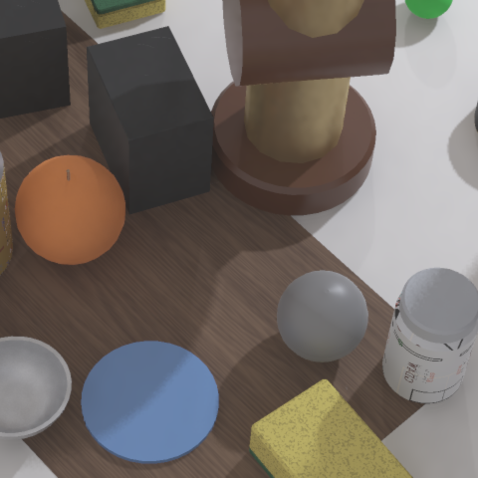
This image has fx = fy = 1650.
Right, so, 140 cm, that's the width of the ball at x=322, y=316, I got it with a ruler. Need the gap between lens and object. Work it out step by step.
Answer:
140 cm can't be right, so I'll go by the picture.
Physical span ≈ 6.5 cm
Opposite edges: (290, 284), (354, 348)
Apparent span = √((354 - 290)² + (348 - 284)²) = 91 px
Depth = focal length · physical span / apparent span = 1650 · 6.5 / 91 = 117.9 cm
